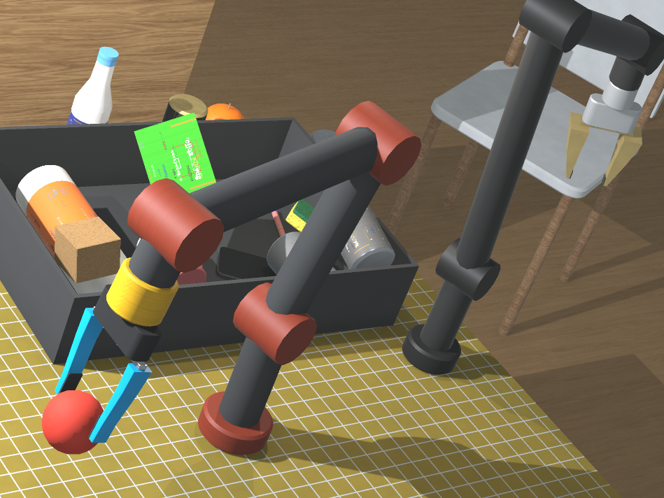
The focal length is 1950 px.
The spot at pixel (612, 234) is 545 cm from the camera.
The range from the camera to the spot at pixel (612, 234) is 545 cm.
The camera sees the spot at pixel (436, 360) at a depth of 299 cm.
